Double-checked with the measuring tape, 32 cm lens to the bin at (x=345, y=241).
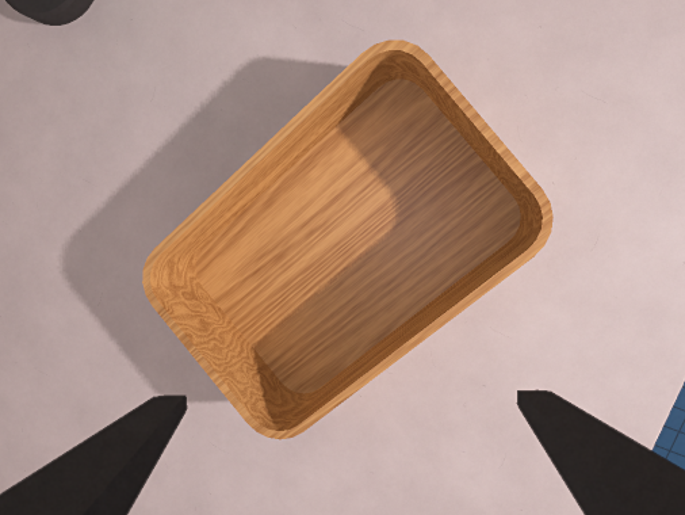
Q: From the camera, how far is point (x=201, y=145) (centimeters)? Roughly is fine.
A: 33 cm.
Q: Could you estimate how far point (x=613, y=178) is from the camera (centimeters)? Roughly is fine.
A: 29 cm.
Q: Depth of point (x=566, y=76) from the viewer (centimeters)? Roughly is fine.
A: 29 cm.
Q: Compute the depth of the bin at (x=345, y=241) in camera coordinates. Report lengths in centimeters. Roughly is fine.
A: 32 cm.
